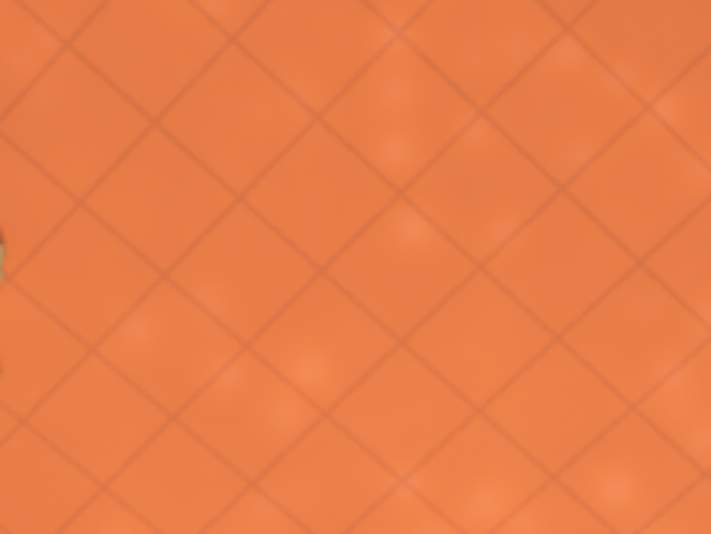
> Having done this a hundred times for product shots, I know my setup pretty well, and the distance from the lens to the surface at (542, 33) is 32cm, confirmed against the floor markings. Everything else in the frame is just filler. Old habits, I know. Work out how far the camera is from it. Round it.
32cm
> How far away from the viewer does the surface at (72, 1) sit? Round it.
31cm
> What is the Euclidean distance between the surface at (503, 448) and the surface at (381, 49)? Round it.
11cm
